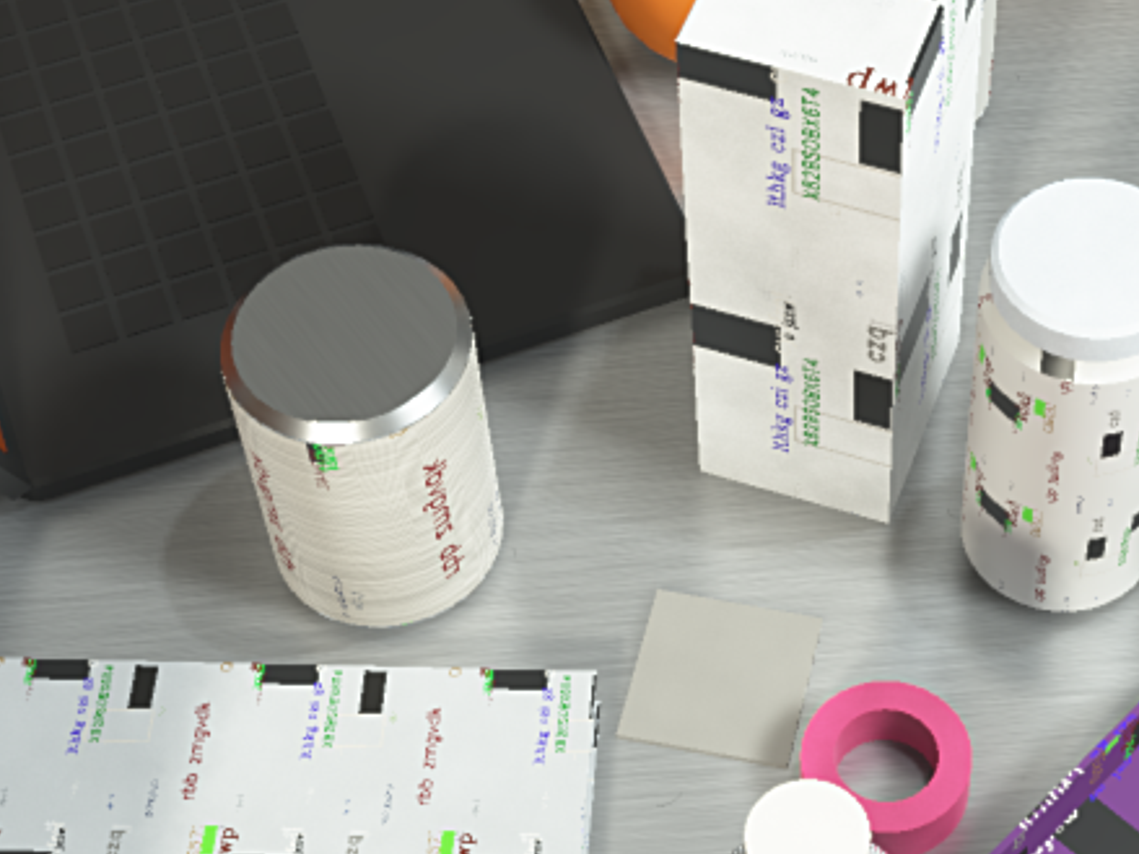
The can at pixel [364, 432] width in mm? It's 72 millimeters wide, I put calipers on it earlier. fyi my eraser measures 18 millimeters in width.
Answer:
Based on your figure, 72 millimeters.
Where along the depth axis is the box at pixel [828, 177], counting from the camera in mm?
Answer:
It's 786 millimeters away.
